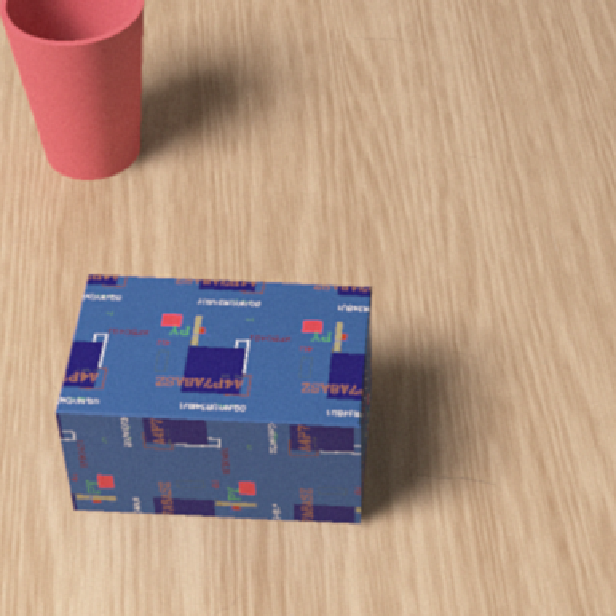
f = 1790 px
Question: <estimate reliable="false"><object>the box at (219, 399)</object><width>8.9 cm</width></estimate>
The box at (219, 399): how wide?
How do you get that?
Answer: Distance from the camera ≈ 68.7 cm
Endpoints: (60, 391), (369, 405)
Span in pixels = √((369 - 60)² + (405 - 391)²) = 309 px
Physical span = distance from the camera × span in pixels / focal length = 68.7 × 309 / 1790 = 11.9 cm
